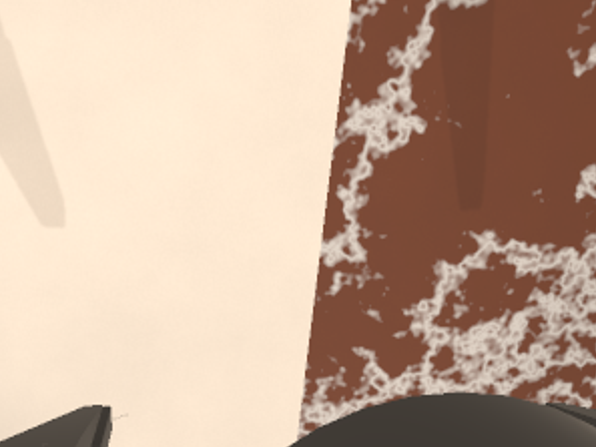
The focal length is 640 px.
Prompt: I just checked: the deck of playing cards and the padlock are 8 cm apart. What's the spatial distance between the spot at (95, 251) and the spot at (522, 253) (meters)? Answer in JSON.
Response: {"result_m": 0.119}

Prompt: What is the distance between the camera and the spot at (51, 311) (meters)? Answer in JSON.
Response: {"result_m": 0.168}

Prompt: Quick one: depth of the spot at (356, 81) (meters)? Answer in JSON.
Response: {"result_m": 0.178}

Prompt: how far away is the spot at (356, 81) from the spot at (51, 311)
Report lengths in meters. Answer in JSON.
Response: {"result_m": 0.103}

